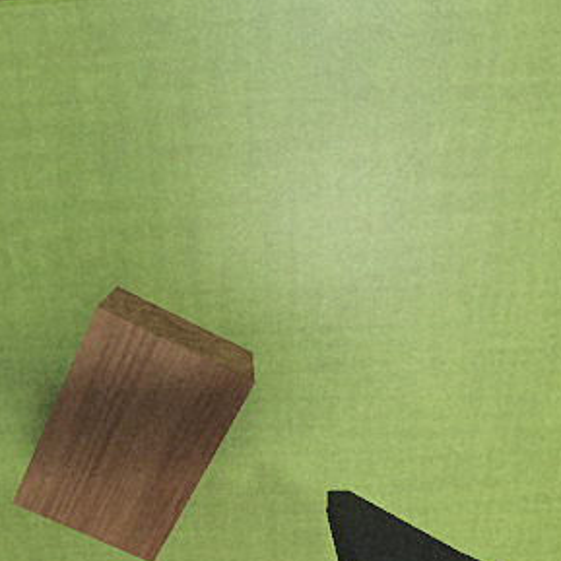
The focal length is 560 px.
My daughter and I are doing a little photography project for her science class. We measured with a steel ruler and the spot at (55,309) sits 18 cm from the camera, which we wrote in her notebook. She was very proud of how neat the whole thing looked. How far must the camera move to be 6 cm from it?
12 cm
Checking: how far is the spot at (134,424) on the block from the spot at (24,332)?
roughly 5.4 cm
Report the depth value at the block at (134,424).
roughly 16 cm
